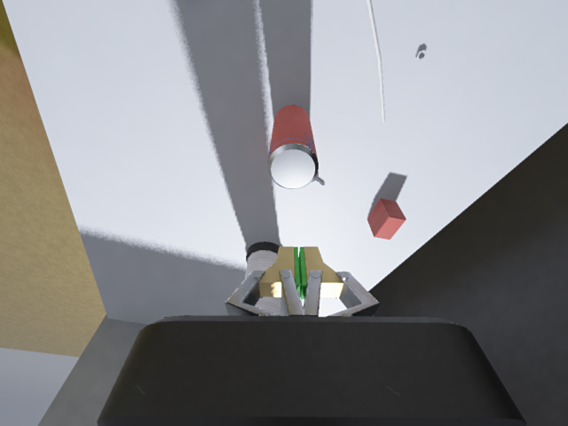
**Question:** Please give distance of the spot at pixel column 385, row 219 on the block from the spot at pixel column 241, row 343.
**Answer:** approx. 14.3 inches

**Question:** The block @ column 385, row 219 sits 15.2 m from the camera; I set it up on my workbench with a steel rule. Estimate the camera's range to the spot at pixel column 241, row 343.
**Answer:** approx. 3.1 inches

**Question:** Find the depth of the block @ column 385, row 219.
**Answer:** I think there's been a mix-up: it looks like 15.2 inches, not 15.2 m.

